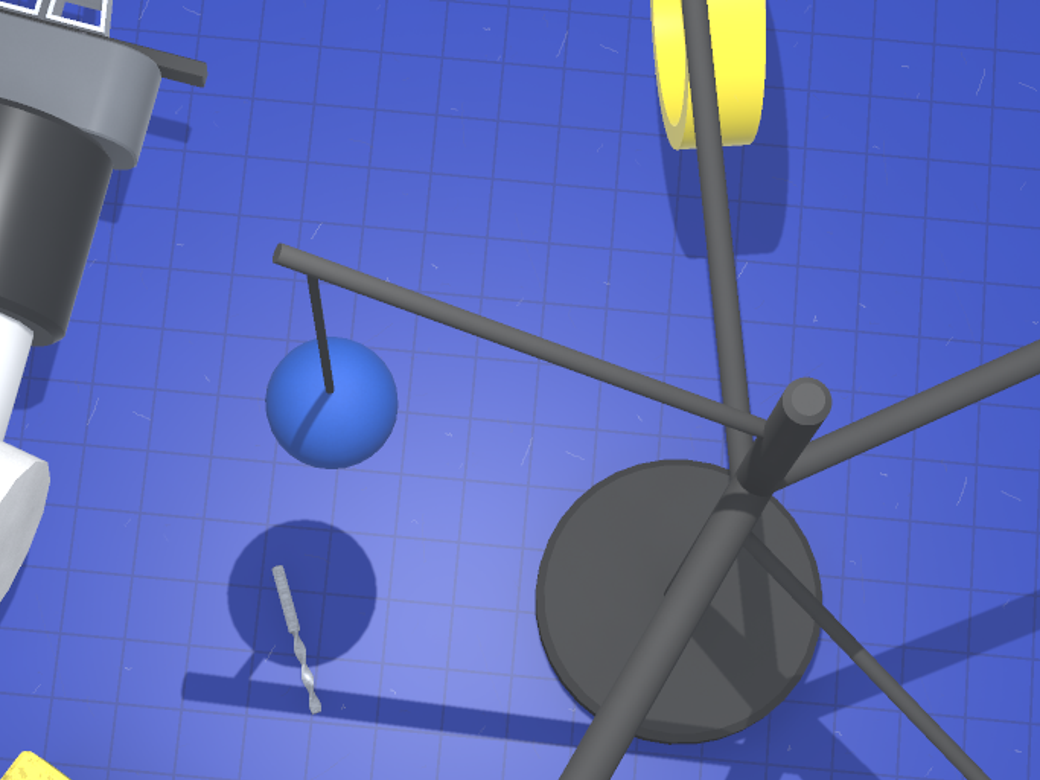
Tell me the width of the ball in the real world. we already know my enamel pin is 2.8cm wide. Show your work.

Depth ~ 68.5 cm
Edge pixels: (265, 402), (396, 402)
Size in pixels = 396 - 265 = 131 px
Focal length ~ 2320 px
Physical size = depth * size in pixels / focal length = 68.5 * 131 / 2320 = 3.9 cm
